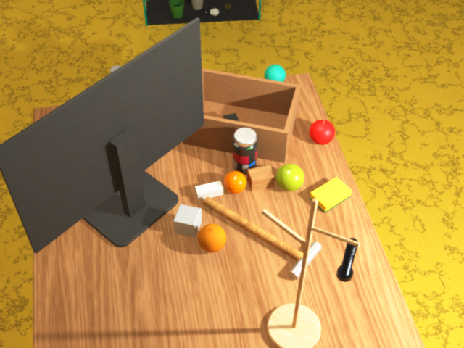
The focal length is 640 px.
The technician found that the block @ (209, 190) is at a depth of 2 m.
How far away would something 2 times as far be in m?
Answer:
That comes to 4 m.
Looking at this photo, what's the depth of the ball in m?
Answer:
The depth is 2.304 m.
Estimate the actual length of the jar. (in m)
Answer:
0.156 m end to end.
